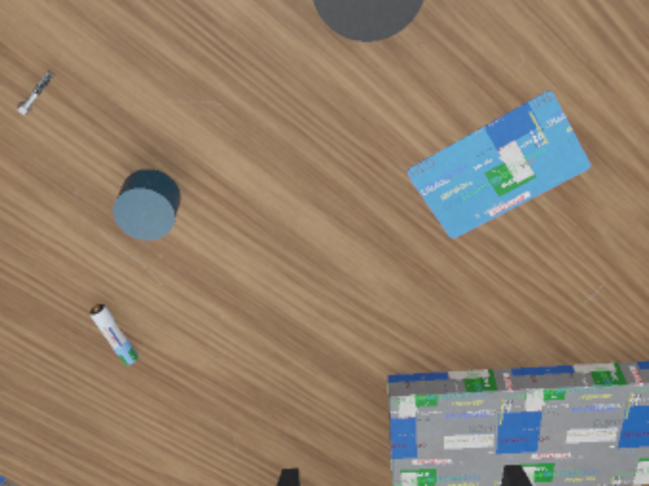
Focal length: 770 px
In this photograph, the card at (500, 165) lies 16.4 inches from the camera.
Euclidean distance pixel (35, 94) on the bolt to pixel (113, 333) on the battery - 6.1 inches
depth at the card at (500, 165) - 16.4 inches
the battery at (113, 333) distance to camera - 18.6 inches
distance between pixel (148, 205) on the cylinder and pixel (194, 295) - 3.2 inches
